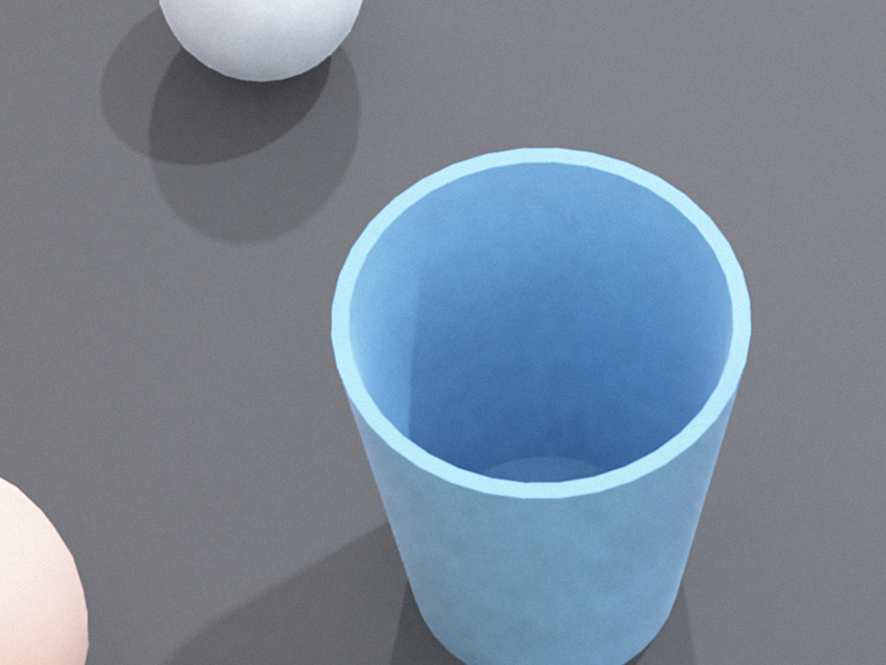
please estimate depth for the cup Approximately 84.9 cm.
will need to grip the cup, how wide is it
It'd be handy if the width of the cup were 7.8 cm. Approximately 7.1 cm.
